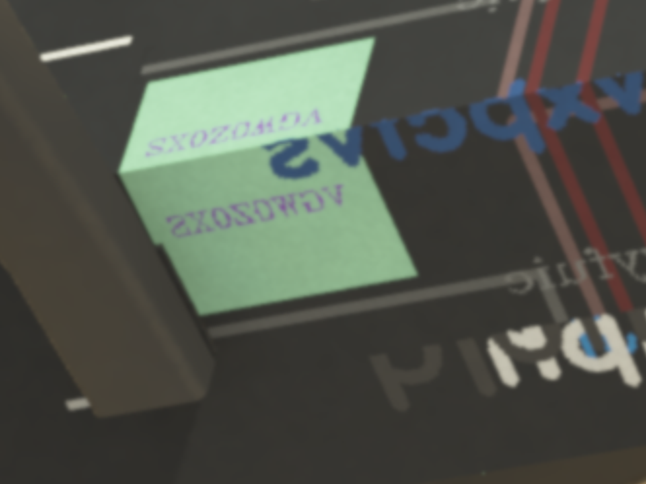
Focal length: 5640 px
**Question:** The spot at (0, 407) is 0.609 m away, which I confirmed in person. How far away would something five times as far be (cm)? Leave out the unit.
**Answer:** 304.5

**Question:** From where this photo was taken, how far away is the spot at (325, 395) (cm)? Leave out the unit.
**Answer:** 59.9

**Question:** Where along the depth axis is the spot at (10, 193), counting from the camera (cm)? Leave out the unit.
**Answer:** 57

